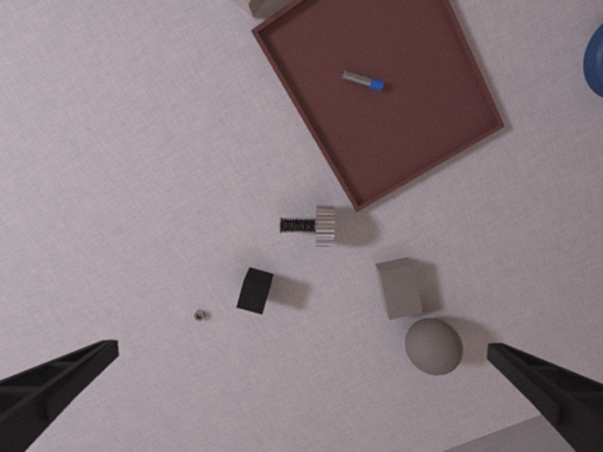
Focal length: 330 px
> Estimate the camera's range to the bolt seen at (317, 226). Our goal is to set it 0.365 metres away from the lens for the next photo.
0.358 metres
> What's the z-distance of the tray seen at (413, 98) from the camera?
0.365 metres
